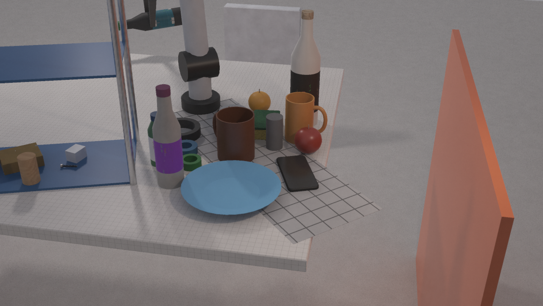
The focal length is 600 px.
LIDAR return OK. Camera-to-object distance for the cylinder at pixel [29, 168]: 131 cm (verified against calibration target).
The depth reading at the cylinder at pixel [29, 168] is 131 cm.
